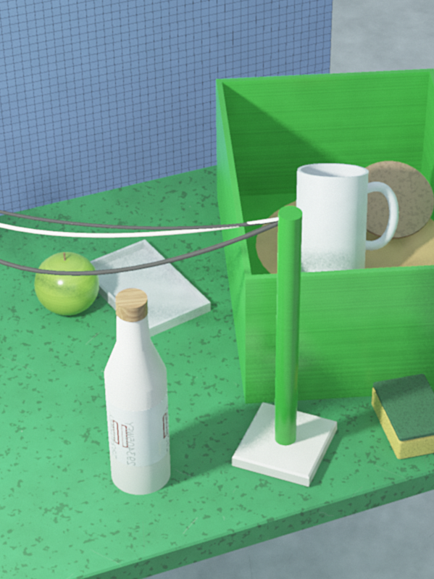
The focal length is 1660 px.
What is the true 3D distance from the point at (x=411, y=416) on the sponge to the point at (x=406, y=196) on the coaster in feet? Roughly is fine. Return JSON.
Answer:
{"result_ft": 1}
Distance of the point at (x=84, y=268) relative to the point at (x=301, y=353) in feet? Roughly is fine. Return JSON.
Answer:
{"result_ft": 1}
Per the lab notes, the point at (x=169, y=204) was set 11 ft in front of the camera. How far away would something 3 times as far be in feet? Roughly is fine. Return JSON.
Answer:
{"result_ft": 33}
